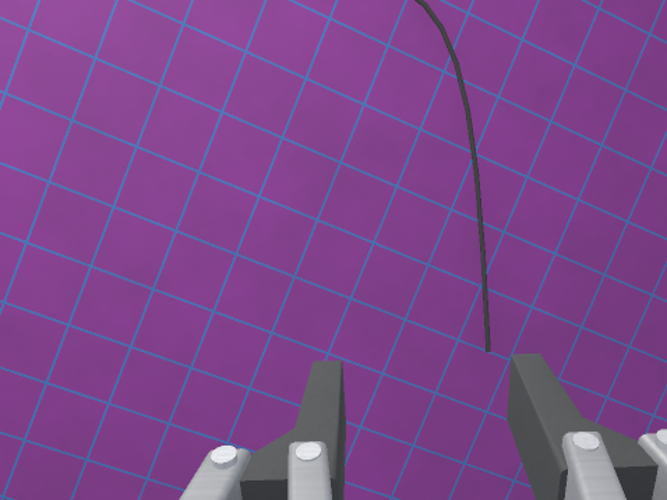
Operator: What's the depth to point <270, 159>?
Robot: 38.7 centimeters
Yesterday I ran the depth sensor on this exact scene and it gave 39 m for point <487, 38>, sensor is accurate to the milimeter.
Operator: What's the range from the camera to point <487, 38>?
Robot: About 38.8 centimeters, going by the photo. Is 39 m a typo?
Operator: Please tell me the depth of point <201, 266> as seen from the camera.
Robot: 39.1 centimeters
